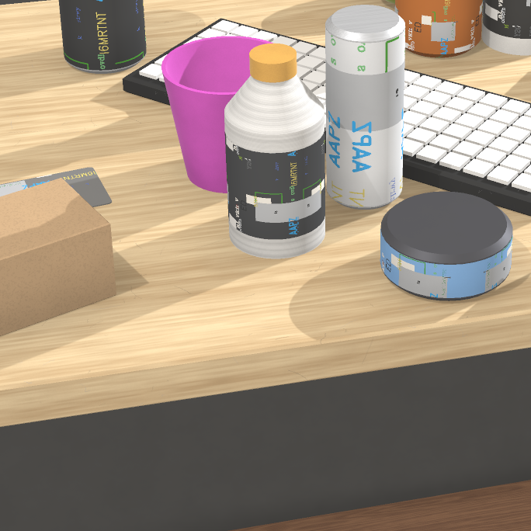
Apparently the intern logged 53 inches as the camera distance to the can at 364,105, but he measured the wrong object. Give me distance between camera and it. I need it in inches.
43.6 inches

